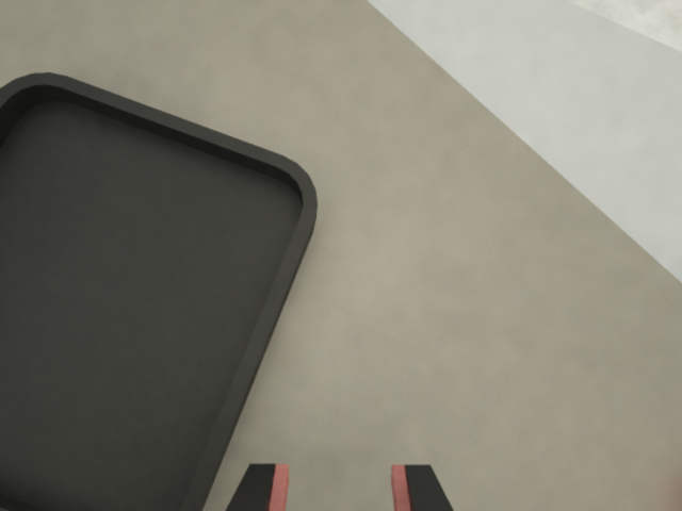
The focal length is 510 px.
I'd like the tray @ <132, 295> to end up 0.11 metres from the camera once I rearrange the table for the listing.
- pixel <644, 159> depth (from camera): 0.21 metres
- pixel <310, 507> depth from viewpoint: 0.16 metres
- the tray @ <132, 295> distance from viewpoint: 0.17 metres
